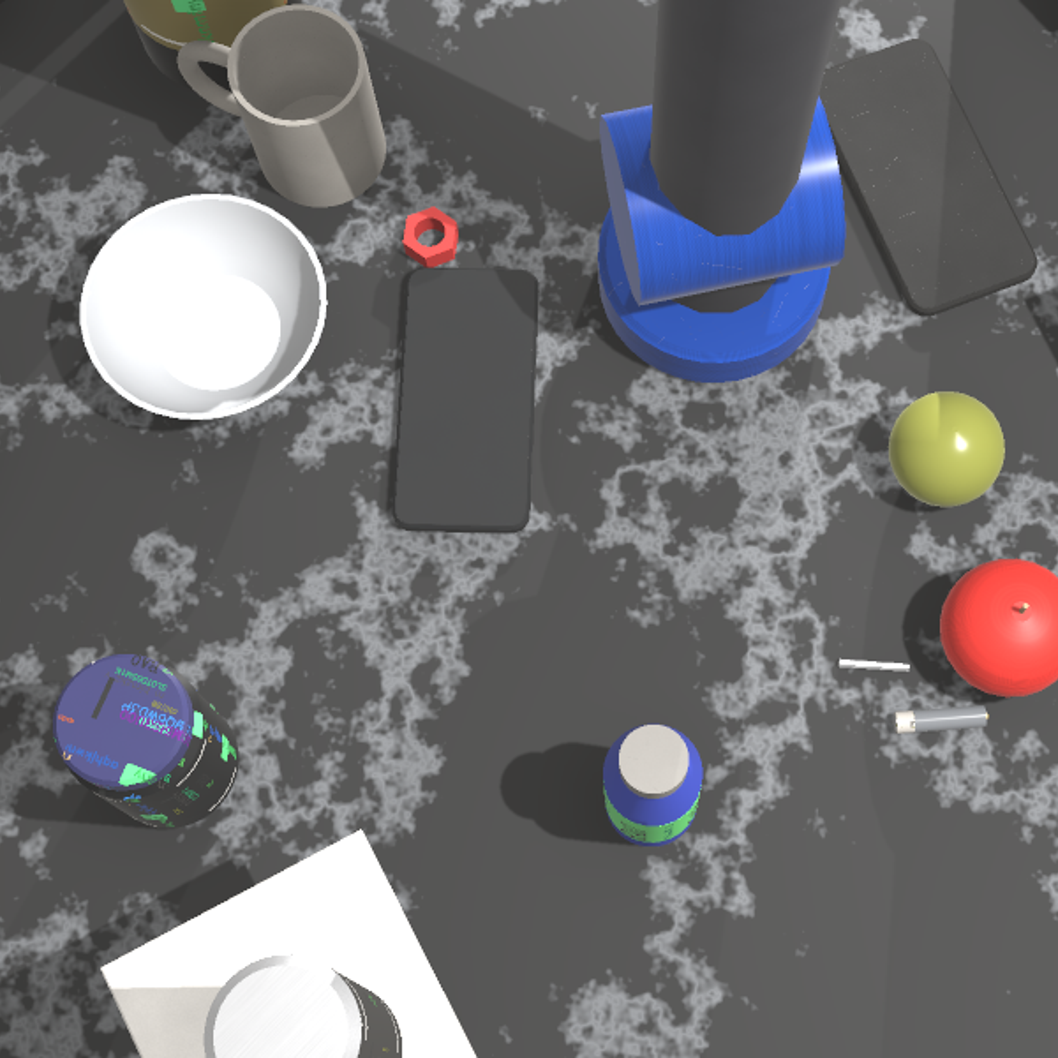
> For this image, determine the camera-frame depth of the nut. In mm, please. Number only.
1027
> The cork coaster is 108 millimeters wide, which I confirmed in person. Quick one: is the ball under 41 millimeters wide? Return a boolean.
false
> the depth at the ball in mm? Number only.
946
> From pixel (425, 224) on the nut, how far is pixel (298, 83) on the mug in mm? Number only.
102
